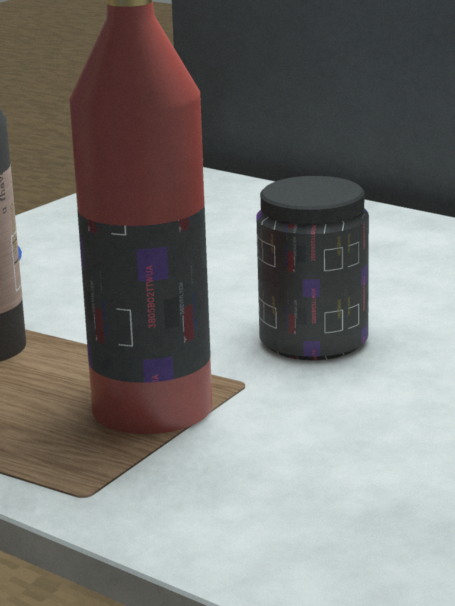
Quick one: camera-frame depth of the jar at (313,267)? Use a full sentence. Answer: The z-distance from the camera to the jar at (313,267) is 113.1 cm.
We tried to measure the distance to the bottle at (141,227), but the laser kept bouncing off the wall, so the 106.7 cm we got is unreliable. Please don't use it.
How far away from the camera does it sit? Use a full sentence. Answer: The depth of the bottle at (141,227) is 99.7 cm.
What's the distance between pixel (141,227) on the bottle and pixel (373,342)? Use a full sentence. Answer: The direct distance between pixel (141,227) on the bottle and pixel (373,342) works out to 27.5 cm.
